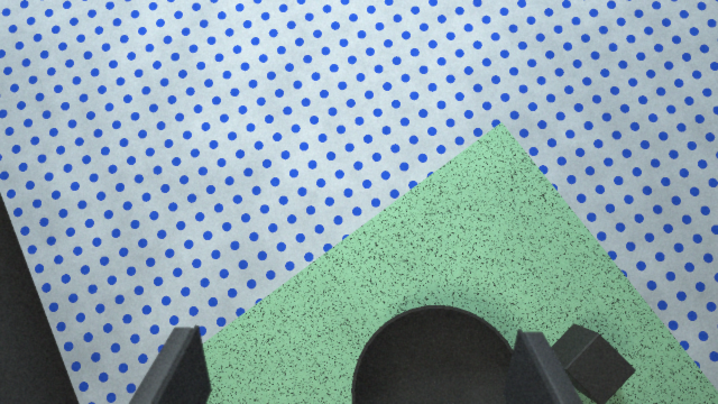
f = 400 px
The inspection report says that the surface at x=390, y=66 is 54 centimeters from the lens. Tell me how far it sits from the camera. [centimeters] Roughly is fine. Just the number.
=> 54
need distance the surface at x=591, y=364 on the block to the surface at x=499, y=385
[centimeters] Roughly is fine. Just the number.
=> 10
